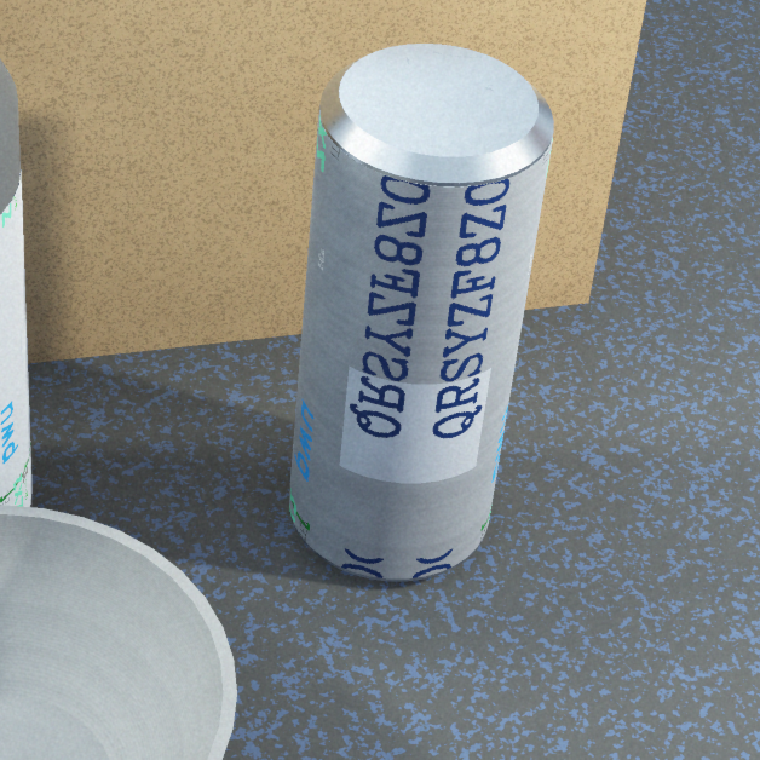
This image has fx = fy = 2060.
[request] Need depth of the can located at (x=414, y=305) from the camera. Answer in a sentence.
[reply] Seen from the camera, the can located at (x=414, y=305) lies at a depth of 18.4 inches.
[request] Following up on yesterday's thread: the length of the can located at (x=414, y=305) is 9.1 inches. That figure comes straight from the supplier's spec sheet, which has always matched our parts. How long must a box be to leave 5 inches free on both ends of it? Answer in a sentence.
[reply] Going by the figure you gave, it's 19.1 inches.
